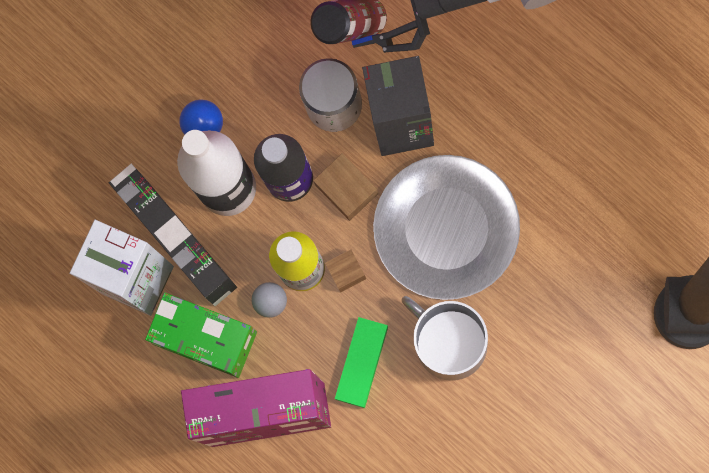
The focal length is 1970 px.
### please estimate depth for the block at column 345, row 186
Estimated at 8.3 feet.

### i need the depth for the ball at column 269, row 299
The ball at column 269, row 299 sits about 8.2 feet away.

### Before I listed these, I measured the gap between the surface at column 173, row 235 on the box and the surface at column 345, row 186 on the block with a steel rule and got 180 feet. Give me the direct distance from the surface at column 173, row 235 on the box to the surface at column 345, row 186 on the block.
That 180 feet doesn't fit this picture. I'd estimate 0.8 feet.

